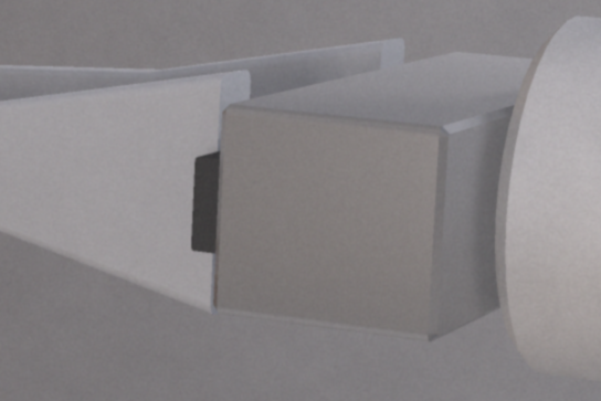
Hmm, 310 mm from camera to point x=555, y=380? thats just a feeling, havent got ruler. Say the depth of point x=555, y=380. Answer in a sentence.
That's 2846 mm.
